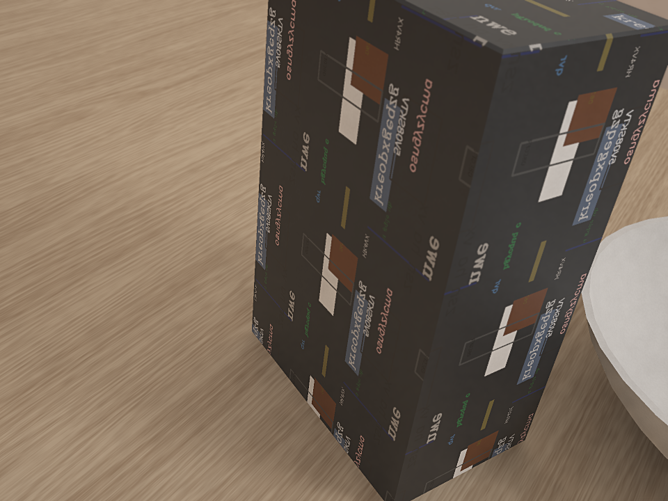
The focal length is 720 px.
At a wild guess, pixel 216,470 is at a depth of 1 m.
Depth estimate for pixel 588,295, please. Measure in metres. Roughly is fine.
0.27
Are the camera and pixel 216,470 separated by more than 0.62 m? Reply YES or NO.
NO
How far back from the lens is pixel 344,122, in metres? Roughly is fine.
0.2
